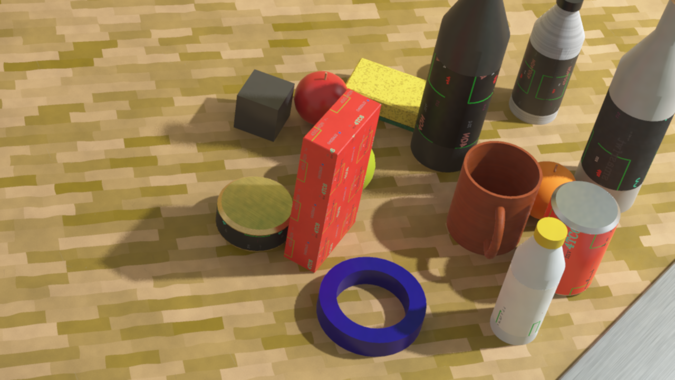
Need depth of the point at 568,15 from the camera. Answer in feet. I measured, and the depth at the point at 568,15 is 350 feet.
I think there's been a mix-up: it looks like 4.7 feet, not 350 feet.
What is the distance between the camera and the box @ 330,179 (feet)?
approx. 4 feet
